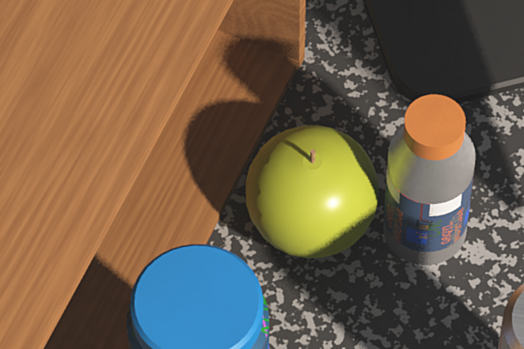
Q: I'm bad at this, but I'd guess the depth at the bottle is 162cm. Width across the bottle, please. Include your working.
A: Depth: about 138.6 cm
Edges: (386, 175), (471, 184)
Apparent span = sqrt((471 - 386)^2 + (184 - 175)^2) = 85 px
Focal length: about 2770 px
Actual span = depth * apparent span / focal length = 138.6 * 85 / 2770 = 4.3 cm
